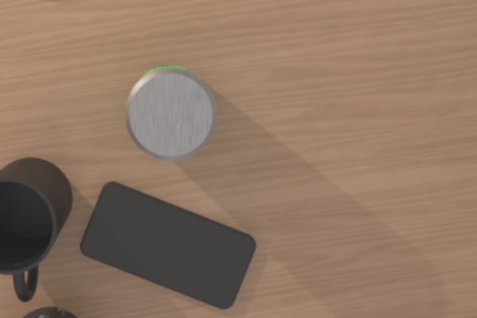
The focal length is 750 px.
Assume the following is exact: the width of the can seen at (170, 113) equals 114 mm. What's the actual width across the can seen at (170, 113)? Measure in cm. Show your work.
Actual size = 11.4 cm, as given
There's nothing to calculate: the width is 11.4 cm.
